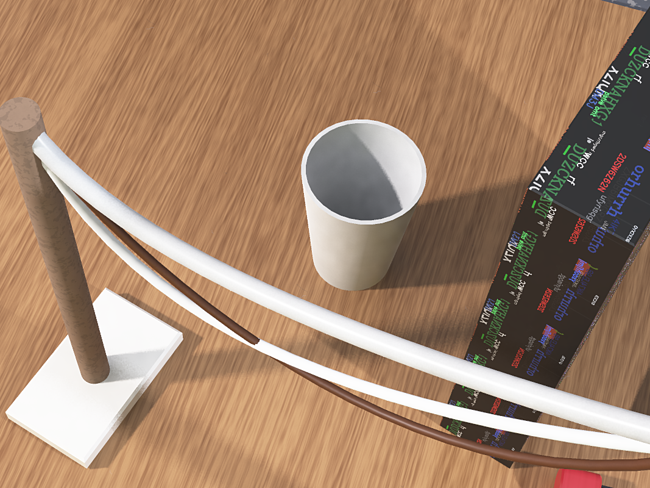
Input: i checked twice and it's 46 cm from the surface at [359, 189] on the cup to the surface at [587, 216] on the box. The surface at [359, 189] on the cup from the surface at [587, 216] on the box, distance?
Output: 46 cm
